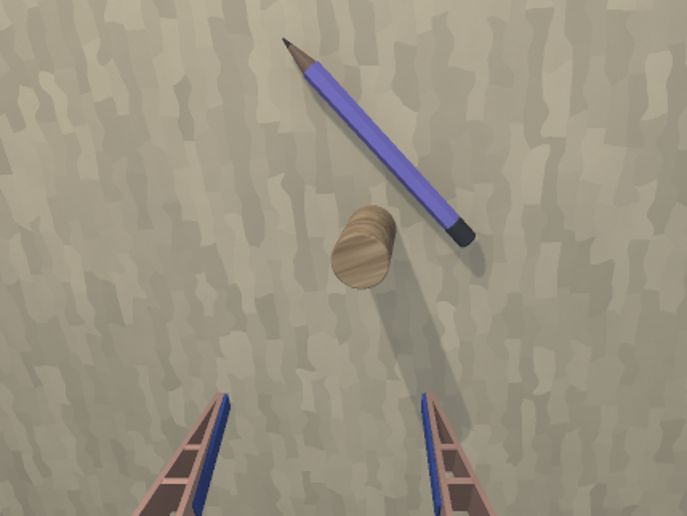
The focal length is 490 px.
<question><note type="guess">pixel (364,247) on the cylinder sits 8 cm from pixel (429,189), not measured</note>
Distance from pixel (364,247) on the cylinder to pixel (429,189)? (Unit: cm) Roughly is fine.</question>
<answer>6 cm.</answer>
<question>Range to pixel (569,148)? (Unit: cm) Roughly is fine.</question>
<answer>24 cm.</answer>
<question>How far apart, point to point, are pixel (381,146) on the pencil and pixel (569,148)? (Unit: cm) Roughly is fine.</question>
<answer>9 cm.</answer>
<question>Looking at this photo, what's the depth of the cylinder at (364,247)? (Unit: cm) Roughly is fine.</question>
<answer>22 cm.</answer>
